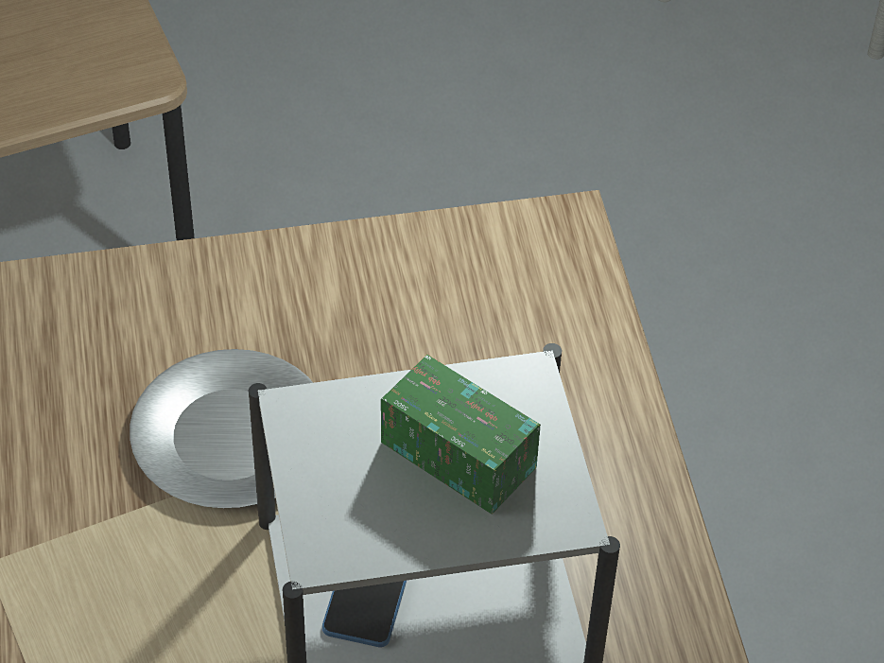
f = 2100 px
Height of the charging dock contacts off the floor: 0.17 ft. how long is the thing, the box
around 0.5 ft
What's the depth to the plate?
around 7.6 ft
